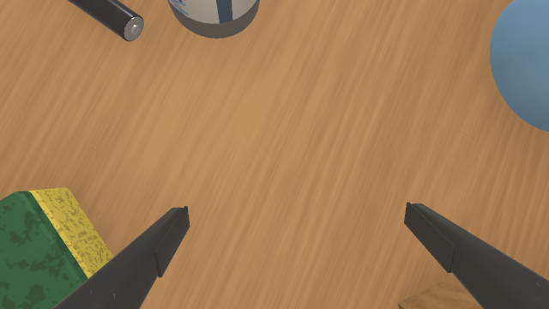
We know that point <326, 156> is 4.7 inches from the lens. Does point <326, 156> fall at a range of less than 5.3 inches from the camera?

Yes

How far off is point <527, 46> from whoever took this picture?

About 4.5 inches

